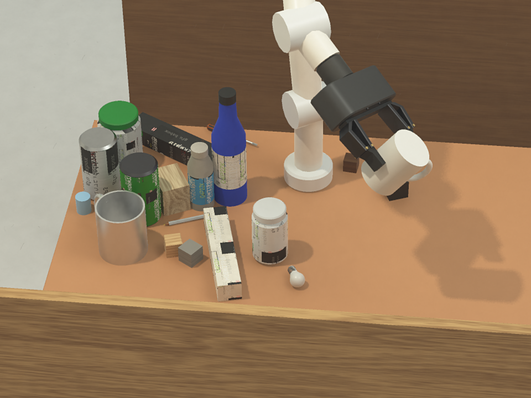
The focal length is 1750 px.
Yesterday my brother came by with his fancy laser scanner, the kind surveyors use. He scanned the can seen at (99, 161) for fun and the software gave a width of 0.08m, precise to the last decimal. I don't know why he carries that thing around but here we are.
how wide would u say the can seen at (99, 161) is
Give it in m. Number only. 0.08
